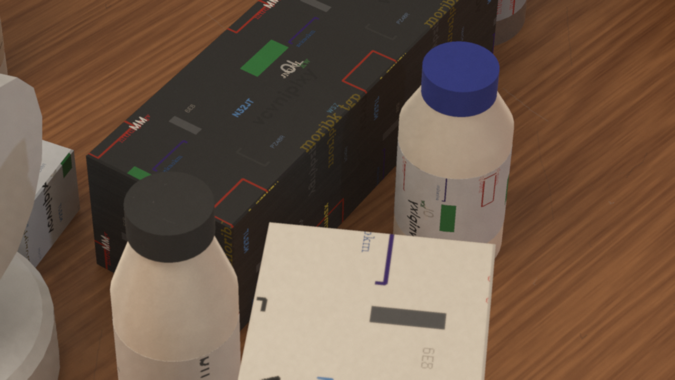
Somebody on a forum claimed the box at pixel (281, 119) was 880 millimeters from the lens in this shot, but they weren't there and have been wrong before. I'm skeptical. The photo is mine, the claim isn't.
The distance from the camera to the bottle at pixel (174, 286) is 656 millimeters.
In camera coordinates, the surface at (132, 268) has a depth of 660 millimeters.
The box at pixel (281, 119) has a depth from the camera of 787 millimeters.
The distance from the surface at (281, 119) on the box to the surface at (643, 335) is 170 millimeters.
